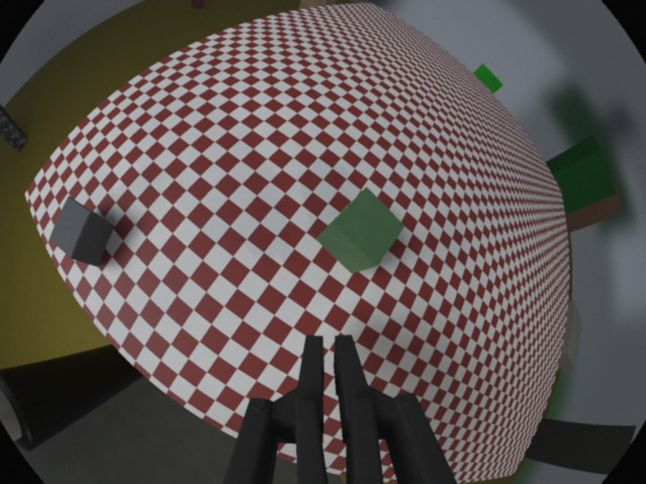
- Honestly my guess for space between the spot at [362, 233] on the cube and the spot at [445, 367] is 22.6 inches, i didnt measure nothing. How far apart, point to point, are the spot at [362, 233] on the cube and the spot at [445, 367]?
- 6.2 inches
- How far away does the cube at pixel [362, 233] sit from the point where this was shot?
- 5.3 inches
